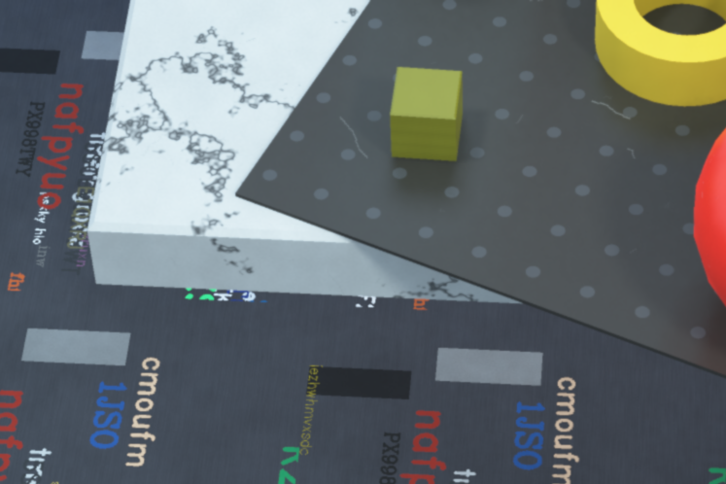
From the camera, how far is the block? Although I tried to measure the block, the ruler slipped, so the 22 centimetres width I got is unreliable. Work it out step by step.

True size: about 2.1 cm
Edges: (391, 111), (462, 116)
Apparent size = sqrt((462 - 391)^2 + (116 - 111)^2) = 71 px
Focal length: about 2970 px
Distance = focal length * true size / apparent size = 2970 * 2.1 / 71 = 87.8 cm
